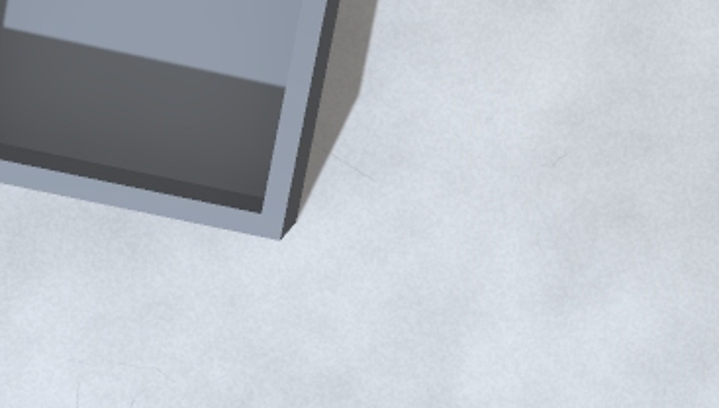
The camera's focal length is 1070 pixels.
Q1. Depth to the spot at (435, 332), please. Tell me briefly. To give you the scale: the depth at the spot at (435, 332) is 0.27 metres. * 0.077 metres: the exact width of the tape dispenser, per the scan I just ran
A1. The stated value is 0.27 metres.

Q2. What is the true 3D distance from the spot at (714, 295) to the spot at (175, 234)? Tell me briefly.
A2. I get 0.134 metres.

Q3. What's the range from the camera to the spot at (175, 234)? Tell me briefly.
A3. It's 0.274 metres away.

